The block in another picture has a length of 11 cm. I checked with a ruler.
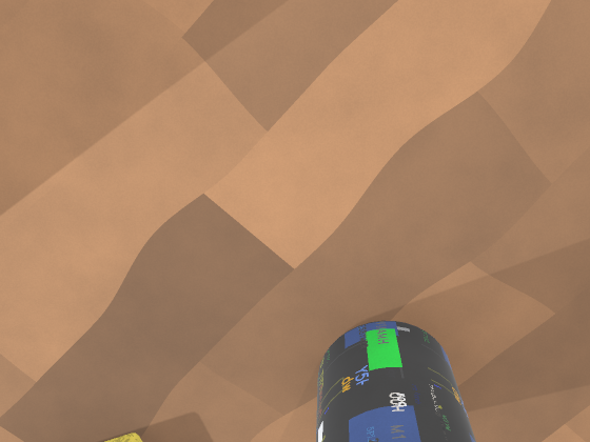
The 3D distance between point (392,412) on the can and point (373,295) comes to 8 cm.
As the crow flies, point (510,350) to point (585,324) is 4 cm.
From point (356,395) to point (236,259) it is 10 cm.
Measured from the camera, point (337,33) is 27 cm away.
